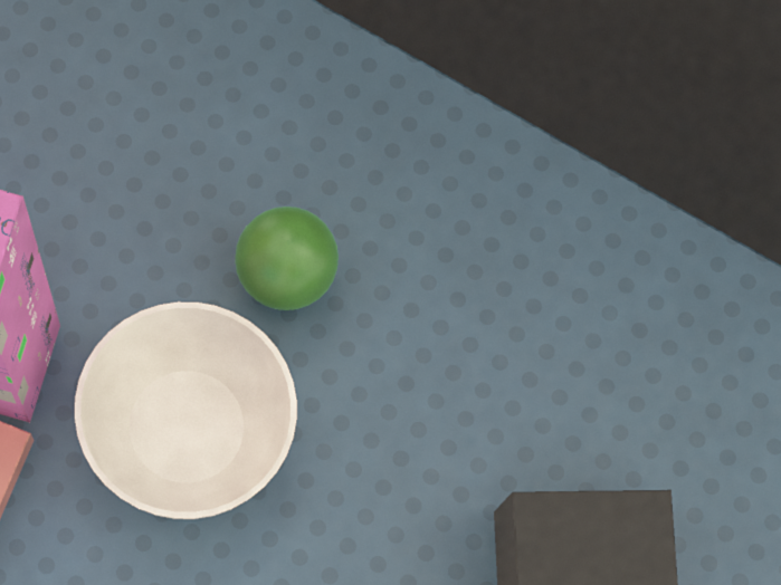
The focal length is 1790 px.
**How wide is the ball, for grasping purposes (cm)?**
5.2 centimeters.

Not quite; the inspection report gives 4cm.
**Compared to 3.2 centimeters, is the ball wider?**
Yes.

